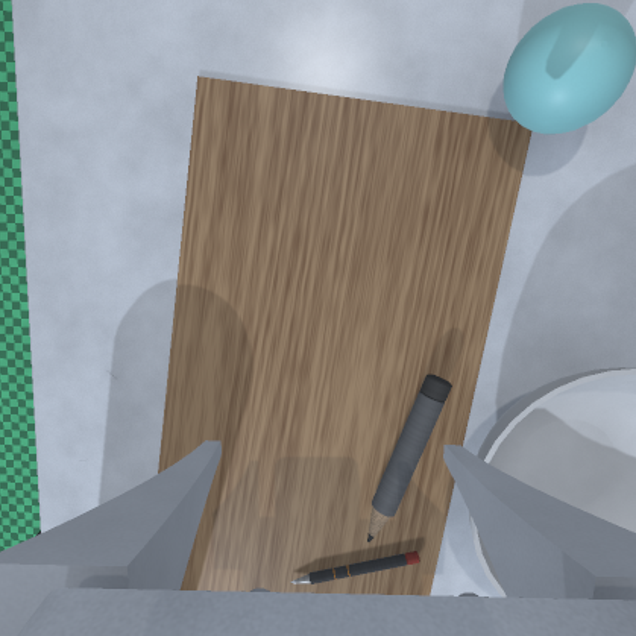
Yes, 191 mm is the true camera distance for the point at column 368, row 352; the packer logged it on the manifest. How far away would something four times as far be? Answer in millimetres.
764 mm
